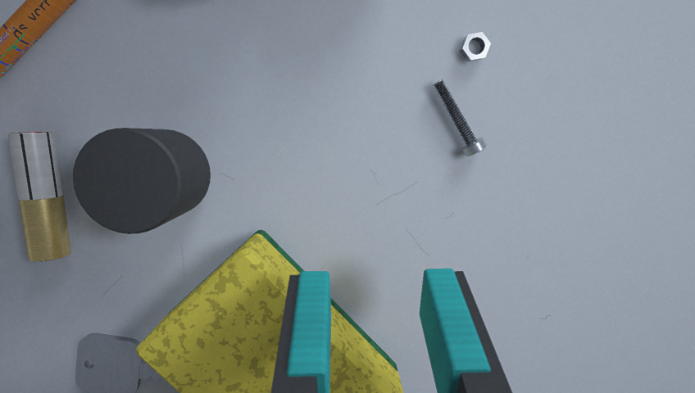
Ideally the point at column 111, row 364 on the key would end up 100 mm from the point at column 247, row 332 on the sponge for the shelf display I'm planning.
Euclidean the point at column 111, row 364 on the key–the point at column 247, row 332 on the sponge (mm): 79
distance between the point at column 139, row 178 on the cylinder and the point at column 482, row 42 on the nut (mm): 137
